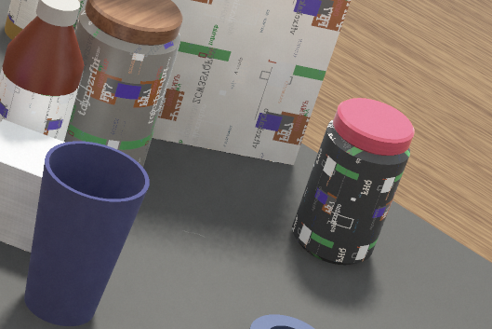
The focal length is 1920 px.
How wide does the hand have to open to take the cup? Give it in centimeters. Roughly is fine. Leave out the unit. 6
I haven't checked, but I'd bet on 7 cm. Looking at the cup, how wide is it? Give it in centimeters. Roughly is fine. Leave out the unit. 6
